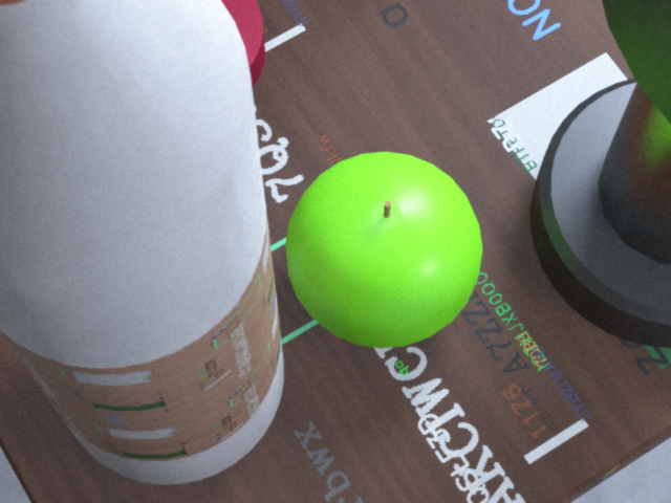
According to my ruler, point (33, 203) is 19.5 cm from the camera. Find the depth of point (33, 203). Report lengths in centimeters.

19.5 cm

